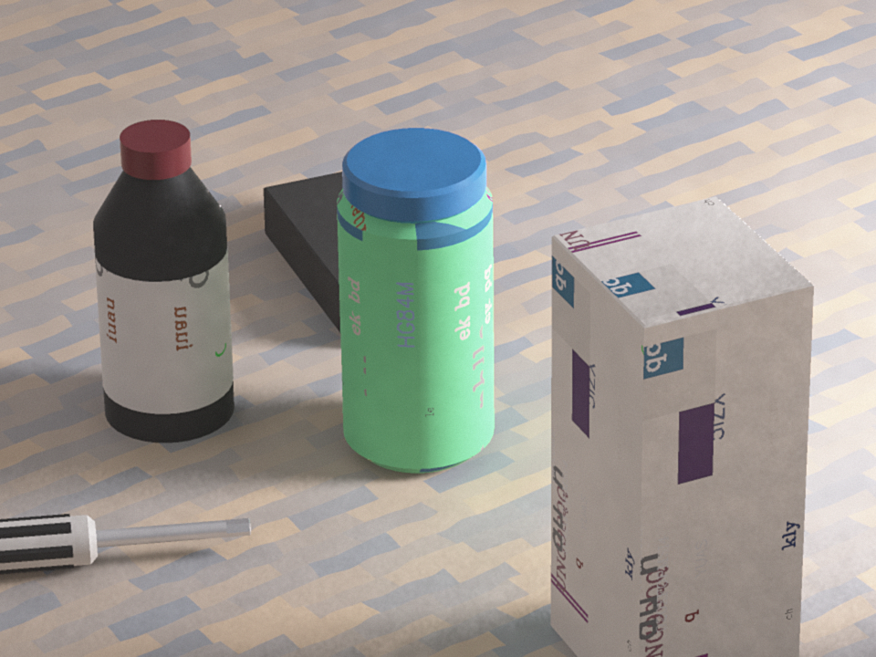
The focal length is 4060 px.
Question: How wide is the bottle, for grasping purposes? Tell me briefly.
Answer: The true width of the bottle is 0.06 meters.

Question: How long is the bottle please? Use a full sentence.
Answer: The overall length of the bottle works out to 0.14 meters.

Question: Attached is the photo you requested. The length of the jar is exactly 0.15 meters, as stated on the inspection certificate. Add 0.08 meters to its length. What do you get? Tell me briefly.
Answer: That would be 0.23 meters.

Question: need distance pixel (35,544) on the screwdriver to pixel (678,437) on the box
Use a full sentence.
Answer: The direct distance between pixel (35,544) on the screwdriver and pixel (678,437) on the box works out to 0.3 meters.

